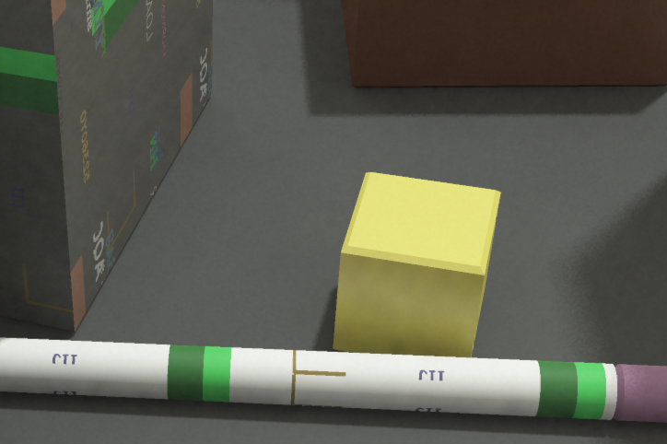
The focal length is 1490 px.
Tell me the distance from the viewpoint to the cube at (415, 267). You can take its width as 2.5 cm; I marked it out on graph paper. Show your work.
Physical size = 2.5 cm (from the question)
Opposite edges: (340, 259), (486, 280)
Size in pixels = sqrt((486 - 340)**2 + (280 - 259)**2) = 148 px
Distance from the camera = focal length * physical size / size in pixels = 1490 * 2.5 / 148 = 25.2 cm
